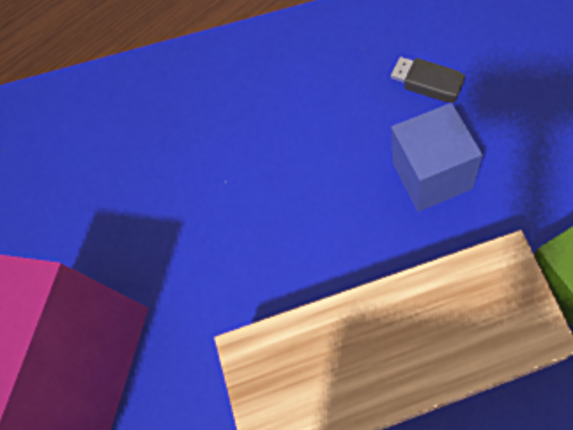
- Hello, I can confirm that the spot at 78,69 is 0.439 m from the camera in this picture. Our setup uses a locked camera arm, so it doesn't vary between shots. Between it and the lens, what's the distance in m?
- 0.439 m
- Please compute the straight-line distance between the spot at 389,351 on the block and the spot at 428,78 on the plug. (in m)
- ~0.211 m
